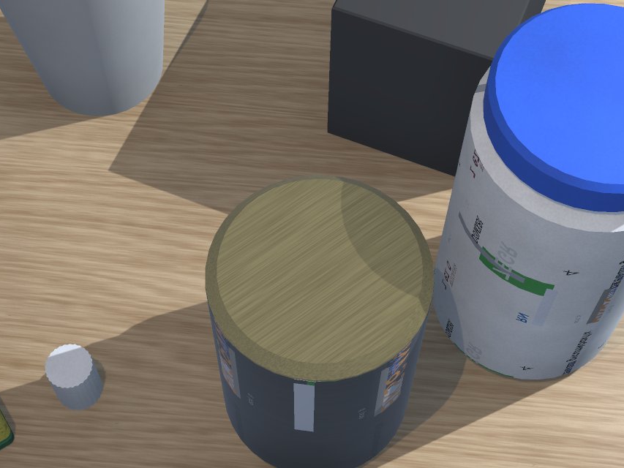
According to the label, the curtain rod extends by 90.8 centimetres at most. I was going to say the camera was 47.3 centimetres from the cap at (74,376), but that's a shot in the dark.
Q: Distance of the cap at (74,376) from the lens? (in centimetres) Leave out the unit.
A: 43.7
